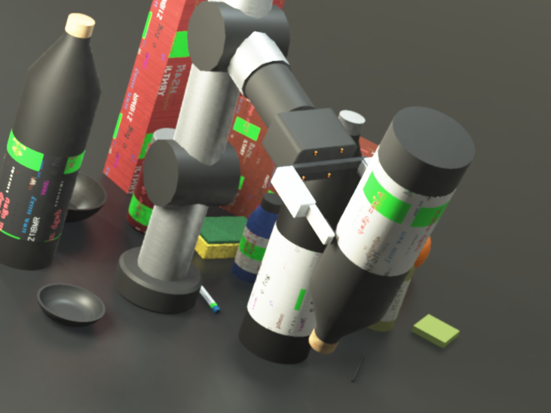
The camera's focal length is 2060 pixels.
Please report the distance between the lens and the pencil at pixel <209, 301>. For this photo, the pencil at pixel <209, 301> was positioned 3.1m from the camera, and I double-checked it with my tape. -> It's 3.1m away.
